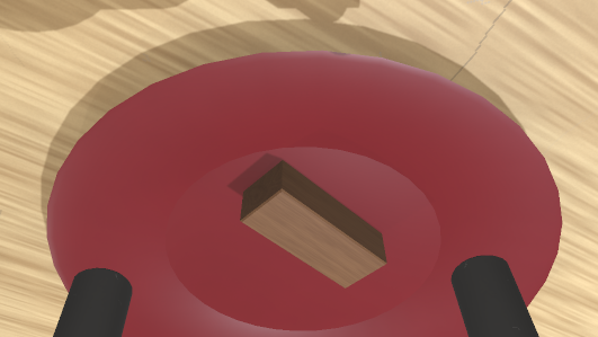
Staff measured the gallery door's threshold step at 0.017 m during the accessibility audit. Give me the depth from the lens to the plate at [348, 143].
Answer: 0.206 m
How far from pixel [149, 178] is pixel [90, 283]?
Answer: 0.107 m
